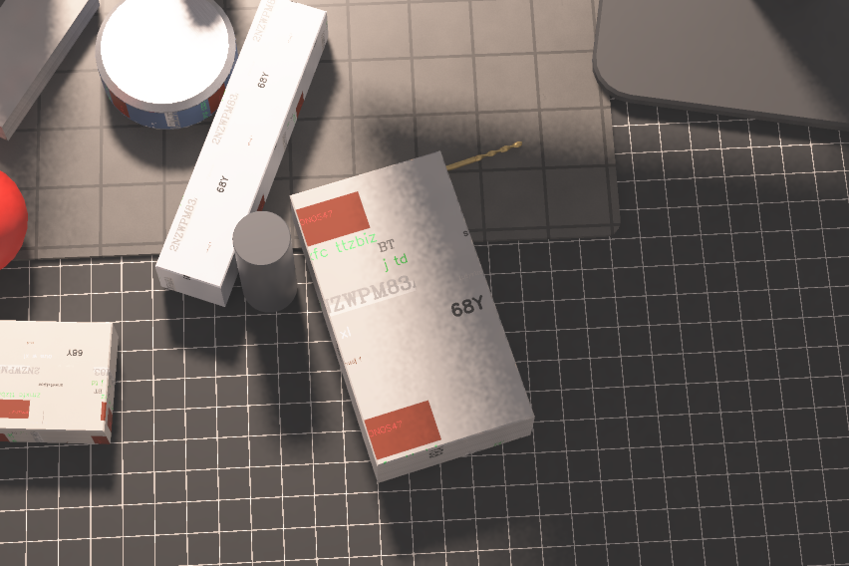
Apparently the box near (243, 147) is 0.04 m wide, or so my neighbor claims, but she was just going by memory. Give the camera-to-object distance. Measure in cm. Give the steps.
Actual size ≈ 4.5 cm
Edge pixels: (207, 135), (279, 162)
Size in pixels = sqrt((279 - 207)^2 + (162 - 135)^2) = 77 px
Focal length ≈ 2110 px
Distance = focal length * actual size / size in pixels = 2110 * 4.5 / 77 = 123.3 cm
